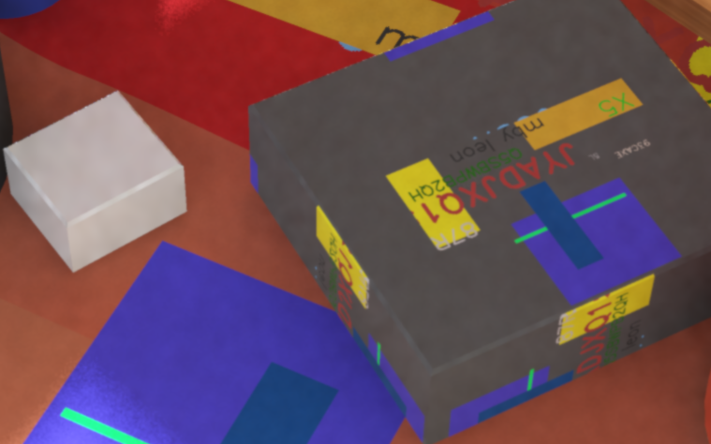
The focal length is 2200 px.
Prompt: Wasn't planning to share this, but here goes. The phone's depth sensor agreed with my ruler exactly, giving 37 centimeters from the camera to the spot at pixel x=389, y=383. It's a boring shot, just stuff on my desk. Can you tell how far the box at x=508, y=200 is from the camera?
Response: ~37 centimeters

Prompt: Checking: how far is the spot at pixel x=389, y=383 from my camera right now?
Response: 37 centimeters

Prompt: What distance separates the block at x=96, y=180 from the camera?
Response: ~38.2 centimeters

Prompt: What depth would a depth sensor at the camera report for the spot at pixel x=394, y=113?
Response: ~38.1 centimeters

